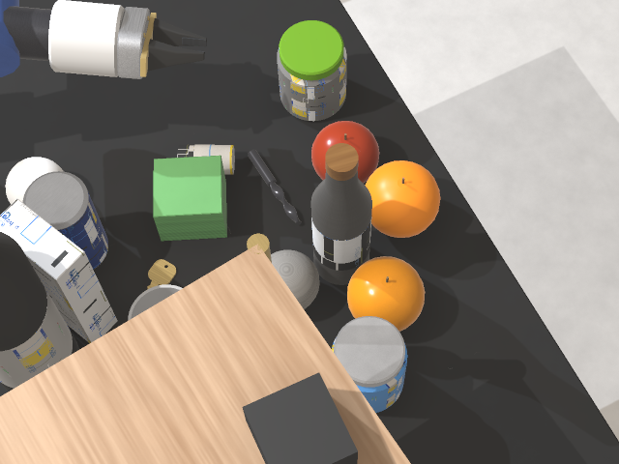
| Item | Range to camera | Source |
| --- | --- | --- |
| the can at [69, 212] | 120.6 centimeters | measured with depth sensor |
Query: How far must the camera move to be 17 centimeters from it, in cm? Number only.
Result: 103.6
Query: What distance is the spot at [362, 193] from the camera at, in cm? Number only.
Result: 115.7
